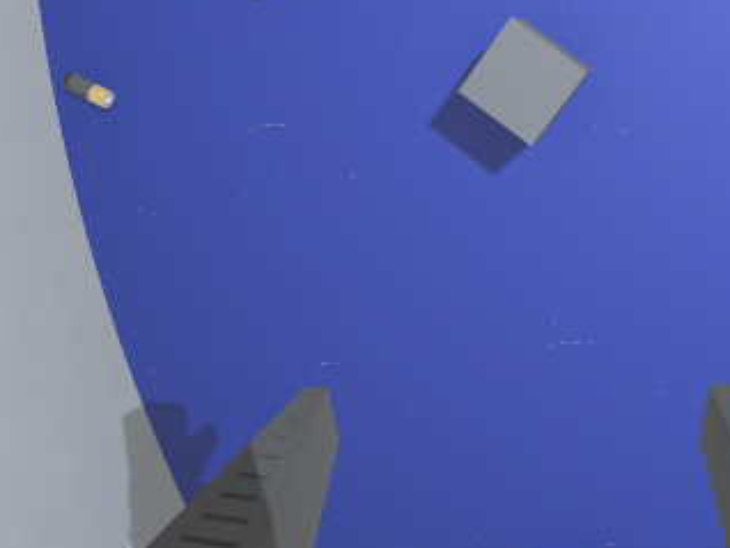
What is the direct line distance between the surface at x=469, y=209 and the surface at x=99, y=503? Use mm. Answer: 514 mm.
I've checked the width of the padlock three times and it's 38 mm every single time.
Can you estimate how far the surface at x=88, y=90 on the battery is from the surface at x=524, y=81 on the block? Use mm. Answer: 355 mm.
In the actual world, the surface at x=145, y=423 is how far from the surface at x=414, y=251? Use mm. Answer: 456 mm.
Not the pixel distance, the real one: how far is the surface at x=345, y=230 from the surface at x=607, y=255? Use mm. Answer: 180 mm.
